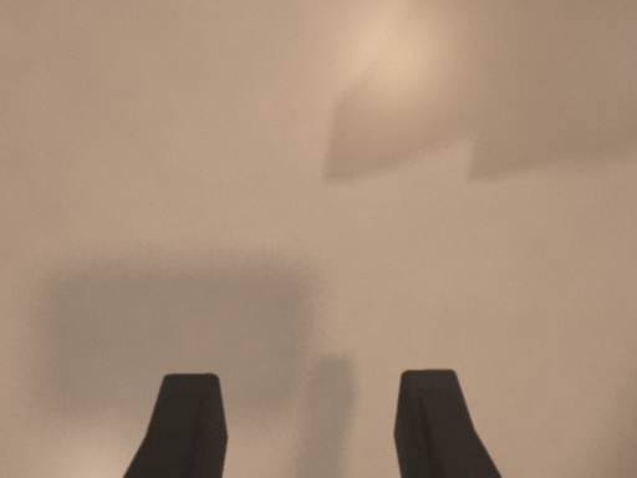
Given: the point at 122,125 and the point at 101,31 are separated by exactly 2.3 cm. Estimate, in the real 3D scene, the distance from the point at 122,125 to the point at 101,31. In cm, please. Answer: 2.3 cm
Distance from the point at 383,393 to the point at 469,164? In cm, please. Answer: 6.6 cm
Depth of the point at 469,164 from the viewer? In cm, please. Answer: 13.1 cm
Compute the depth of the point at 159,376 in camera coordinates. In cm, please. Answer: 13.6 cm
